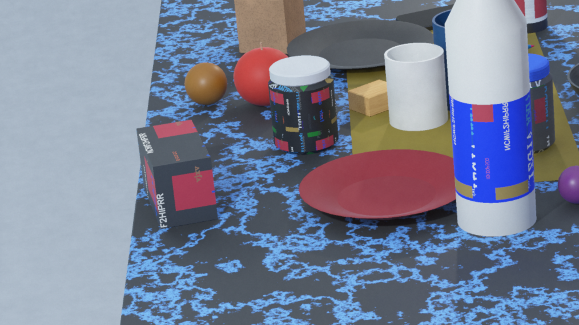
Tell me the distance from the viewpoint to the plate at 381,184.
about 2.26 meters
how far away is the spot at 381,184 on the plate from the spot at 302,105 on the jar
about 0.16 meters
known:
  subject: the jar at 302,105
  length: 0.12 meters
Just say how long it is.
0.12 meters
